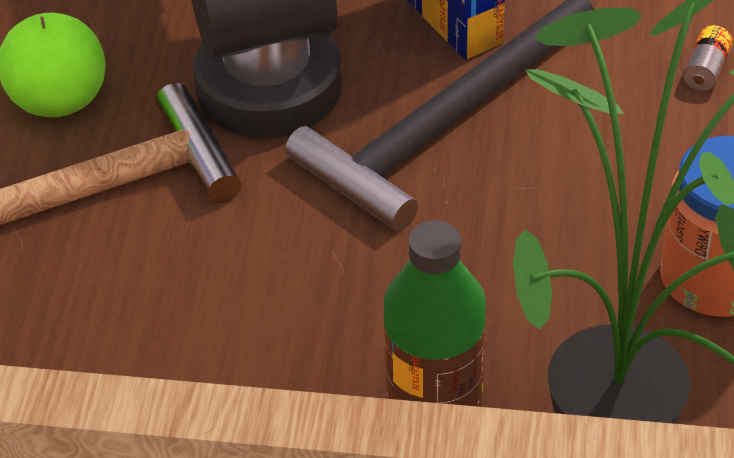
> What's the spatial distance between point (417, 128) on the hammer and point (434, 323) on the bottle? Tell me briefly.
Roughly 302 mm in a straight line.
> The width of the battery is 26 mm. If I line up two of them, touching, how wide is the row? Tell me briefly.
Going by the figure you gave, it's 52 mm.
